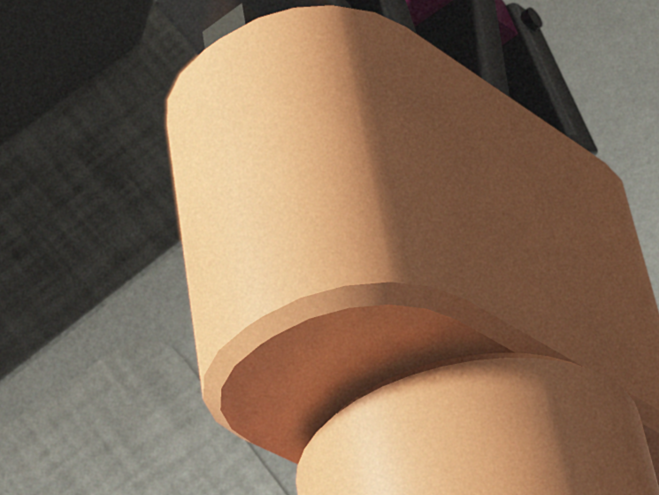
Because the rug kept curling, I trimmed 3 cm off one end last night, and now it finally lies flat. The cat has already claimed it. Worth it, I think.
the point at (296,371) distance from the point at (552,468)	4 cm.
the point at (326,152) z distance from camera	34 cm.
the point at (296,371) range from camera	34 cm.
